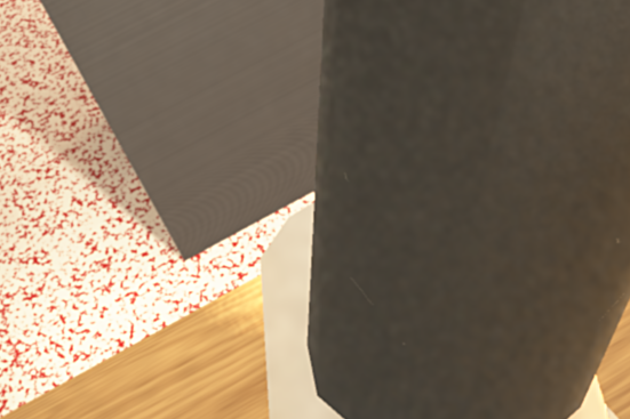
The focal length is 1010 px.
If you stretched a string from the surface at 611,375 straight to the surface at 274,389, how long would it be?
7.5 inches
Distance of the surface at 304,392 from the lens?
11.9 inches
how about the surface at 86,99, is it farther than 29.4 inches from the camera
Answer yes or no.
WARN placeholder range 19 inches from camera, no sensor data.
yes
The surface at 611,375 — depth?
17.7 inches
